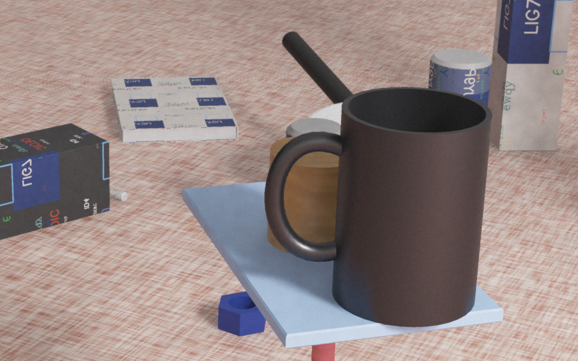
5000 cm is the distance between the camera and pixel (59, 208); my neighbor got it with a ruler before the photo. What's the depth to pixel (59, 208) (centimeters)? It looks closer to 136.1 cm, so I'd double-check that 5000 cm.
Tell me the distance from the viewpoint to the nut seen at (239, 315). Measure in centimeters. Roughly 115.6 cm.
